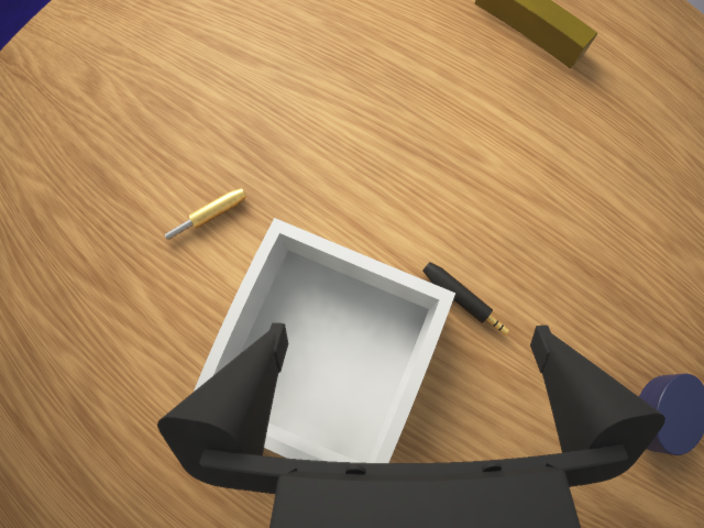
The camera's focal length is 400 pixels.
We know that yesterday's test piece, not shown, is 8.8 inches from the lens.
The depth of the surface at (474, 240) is 8.2 inches.
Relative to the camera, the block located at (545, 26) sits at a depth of 9.2 inches.
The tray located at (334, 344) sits 7.5 inches from the camera.
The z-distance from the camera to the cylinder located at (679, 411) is 6.3 inches.
